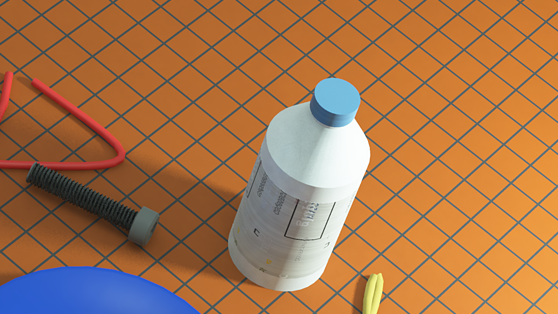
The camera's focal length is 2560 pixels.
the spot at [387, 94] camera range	1.86 metres
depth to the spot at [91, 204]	1.72 metres
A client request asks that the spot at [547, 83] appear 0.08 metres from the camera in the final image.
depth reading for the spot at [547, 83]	1.9 metres
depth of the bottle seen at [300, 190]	1.64 metres
